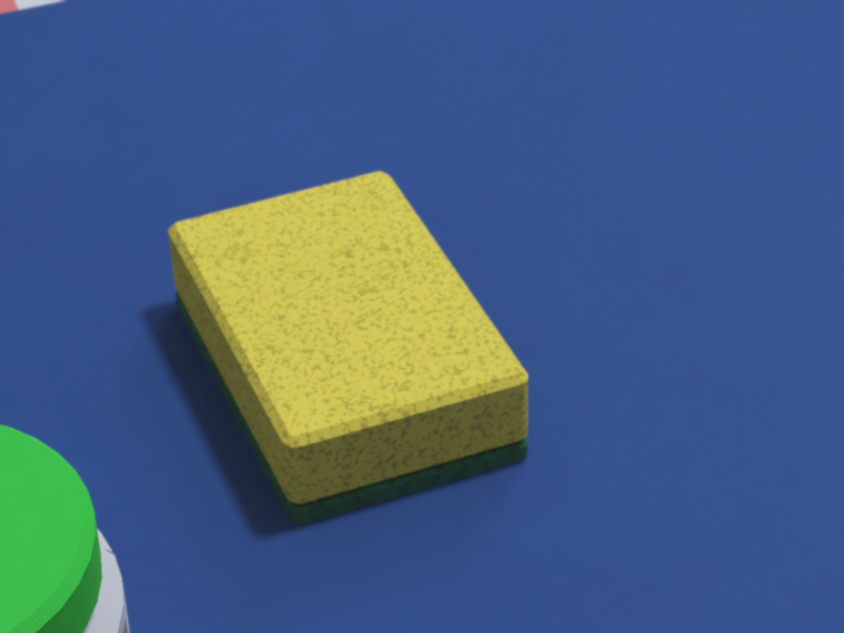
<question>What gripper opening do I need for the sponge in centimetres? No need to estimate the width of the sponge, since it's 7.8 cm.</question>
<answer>7.8 cm</answer>
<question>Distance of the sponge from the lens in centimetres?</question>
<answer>61.9 cm</answer>
